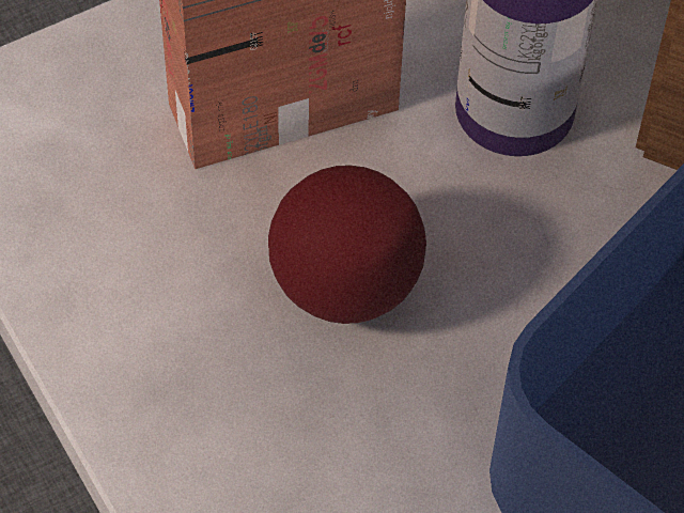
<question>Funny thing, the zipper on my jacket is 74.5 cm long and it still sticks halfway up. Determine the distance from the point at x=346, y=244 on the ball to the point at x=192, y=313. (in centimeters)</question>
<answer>~9 cm</answer>
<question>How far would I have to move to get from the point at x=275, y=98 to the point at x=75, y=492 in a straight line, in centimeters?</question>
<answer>~84 cm</answer>
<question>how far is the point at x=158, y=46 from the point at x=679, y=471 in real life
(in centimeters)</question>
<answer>~31.5 cm</answer>
